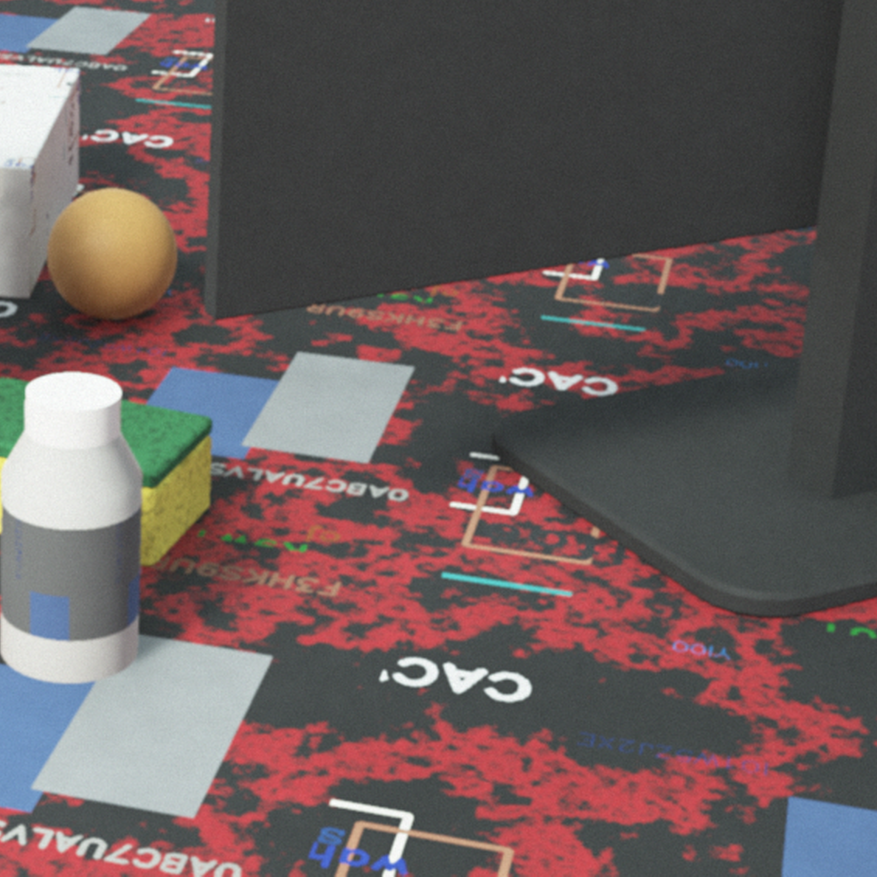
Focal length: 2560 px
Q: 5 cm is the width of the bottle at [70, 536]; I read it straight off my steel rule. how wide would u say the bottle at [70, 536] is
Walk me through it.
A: Real size ≈ 5.0 cm (your figure)
There's nothing to calculate: the width is 5.0 cm.
